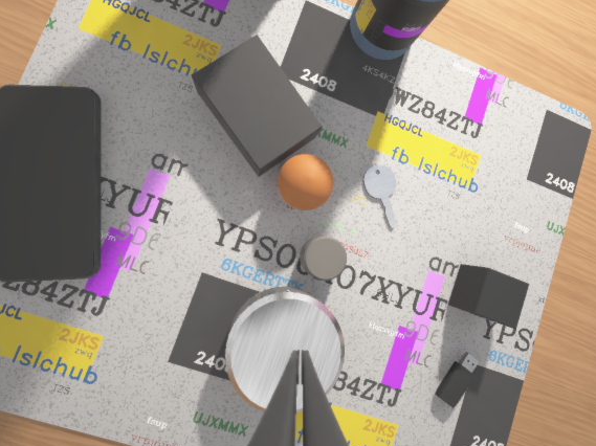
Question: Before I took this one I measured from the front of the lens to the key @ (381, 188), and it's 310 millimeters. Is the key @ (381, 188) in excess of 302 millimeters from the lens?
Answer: yes

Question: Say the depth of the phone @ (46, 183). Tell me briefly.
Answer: The distance from the camera to the phone @ (46, 183) is 265 millimeters.

